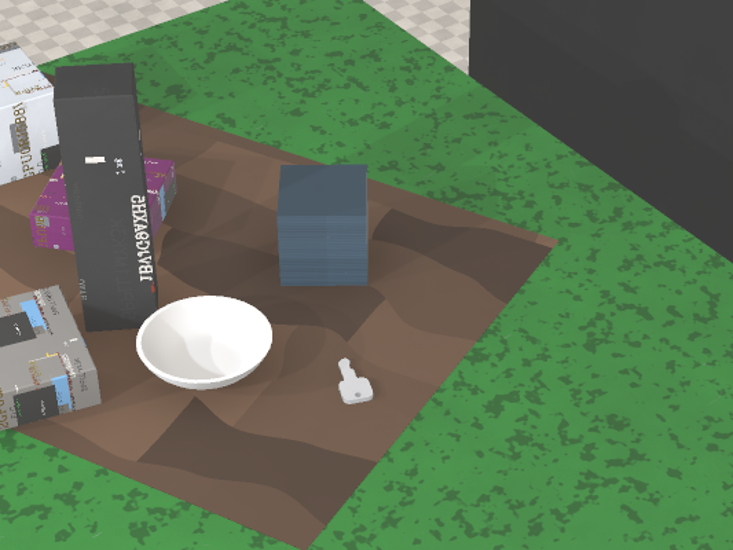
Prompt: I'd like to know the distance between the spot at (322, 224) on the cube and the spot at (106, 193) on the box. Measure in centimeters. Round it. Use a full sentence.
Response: The vector from the spot at (322, 224) on the cube to the spot at (106, 193) on the box has a length of 14 cm.

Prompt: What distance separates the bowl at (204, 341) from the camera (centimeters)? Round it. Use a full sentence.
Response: The distance from the camera to the bowl at (204, 341) is 113 cm.

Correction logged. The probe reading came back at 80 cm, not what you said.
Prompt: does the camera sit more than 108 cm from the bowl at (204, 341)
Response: no

